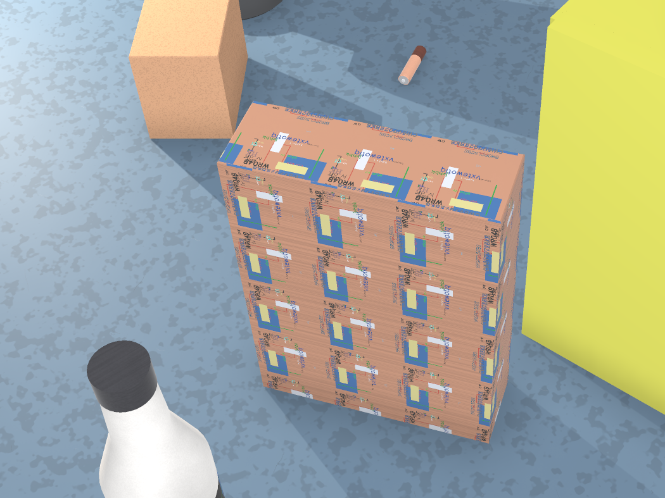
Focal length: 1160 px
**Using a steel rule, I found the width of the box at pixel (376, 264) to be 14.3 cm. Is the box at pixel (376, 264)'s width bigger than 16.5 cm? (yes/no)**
No.

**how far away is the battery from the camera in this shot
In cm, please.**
That's 84.2 cm.

